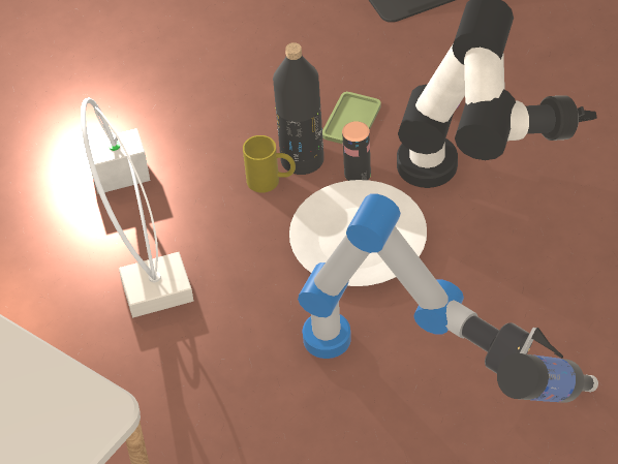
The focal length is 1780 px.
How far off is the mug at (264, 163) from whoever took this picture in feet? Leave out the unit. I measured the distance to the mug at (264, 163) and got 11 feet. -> 11
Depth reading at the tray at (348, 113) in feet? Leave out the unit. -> 11.6
